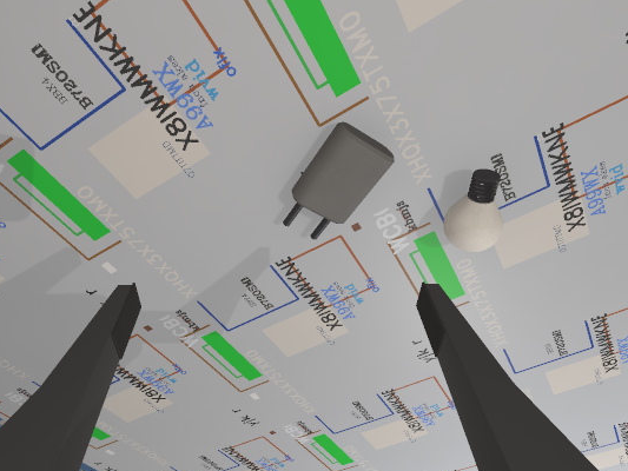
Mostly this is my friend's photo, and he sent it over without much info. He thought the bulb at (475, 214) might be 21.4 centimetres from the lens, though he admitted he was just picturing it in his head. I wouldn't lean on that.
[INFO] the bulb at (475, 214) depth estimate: 22.8 centimetres.
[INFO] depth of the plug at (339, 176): 21.6 centimetres.
